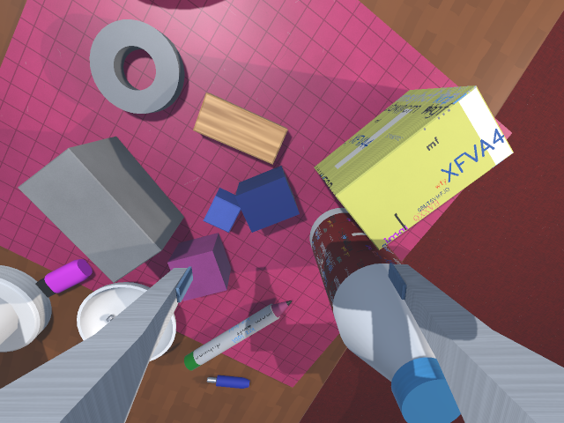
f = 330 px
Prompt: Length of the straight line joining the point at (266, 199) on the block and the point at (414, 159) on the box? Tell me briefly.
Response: They're about 11.5 cm apart.

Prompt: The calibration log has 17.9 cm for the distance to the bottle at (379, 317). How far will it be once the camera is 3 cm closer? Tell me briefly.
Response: It works out to 14.9 cm.

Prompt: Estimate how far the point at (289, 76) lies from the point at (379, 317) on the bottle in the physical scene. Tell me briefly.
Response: I get 20.6 cm.

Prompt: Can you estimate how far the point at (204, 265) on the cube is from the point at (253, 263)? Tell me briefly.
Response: It comes to 6.2 cm.

